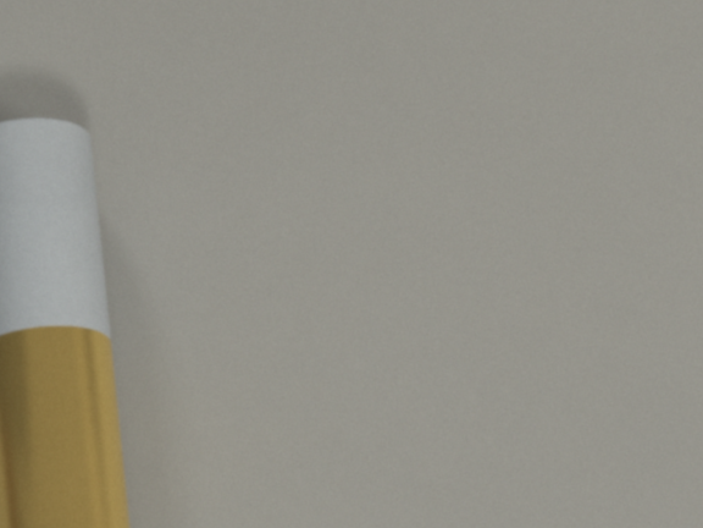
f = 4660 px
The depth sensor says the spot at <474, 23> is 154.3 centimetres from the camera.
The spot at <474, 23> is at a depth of 154.3 centimetres.
